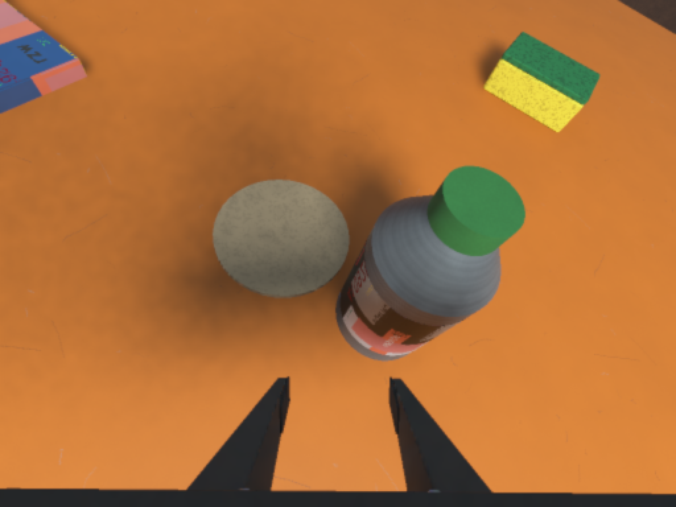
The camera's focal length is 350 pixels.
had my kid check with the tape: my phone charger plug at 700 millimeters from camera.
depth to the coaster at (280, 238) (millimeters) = 232
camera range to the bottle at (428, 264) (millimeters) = 130
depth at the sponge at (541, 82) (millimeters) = 329
